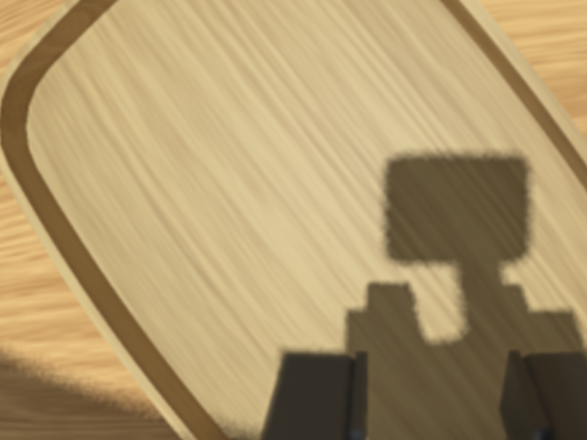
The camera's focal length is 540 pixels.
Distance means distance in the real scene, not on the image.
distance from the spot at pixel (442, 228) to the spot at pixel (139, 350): 113 mm
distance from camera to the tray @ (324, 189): 175 mm
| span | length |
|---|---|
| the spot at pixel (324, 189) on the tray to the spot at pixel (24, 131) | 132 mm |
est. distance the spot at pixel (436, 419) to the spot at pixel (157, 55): 173 mm
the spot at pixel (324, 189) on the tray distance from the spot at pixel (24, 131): 132 mm
